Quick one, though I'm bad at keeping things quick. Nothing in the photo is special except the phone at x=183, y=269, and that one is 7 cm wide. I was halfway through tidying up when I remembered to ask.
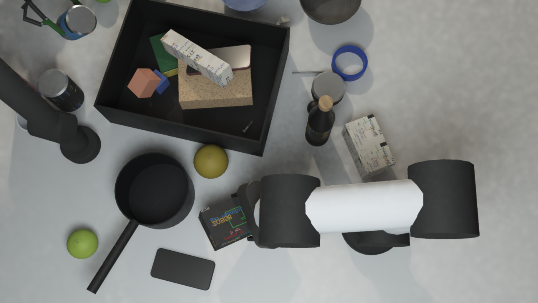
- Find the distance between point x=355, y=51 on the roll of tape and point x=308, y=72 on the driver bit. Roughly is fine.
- 14 cm
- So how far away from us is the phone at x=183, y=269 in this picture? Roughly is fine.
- 115 cm
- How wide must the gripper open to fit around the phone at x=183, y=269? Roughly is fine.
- 7 cm
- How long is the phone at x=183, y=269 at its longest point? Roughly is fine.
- 14 cm
